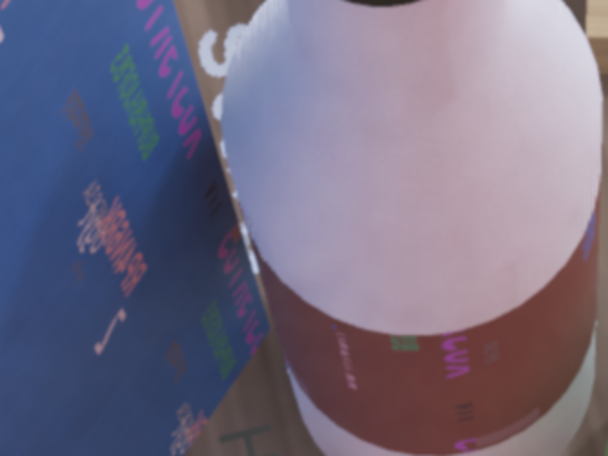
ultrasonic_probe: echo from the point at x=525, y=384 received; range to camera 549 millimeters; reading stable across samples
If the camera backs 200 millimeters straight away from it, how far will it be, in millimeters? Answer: 749
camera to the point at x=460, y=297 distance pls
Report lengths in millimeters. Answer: 489
